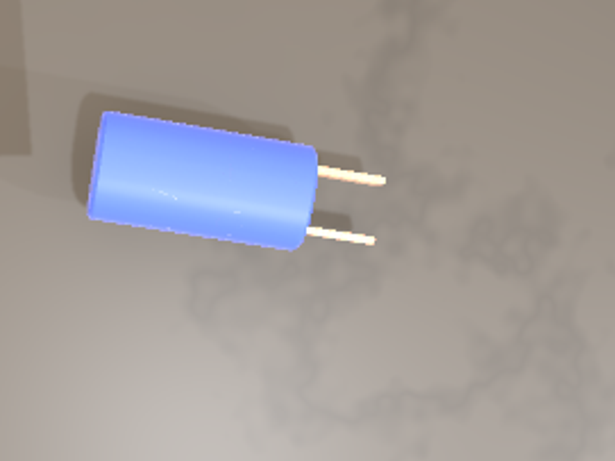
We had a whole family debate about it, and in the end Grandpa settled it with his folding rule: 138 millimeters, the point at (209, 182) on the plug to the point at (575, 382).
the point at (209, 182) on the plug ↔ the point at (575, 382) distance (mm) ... 138
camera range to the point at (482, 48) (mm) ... 292
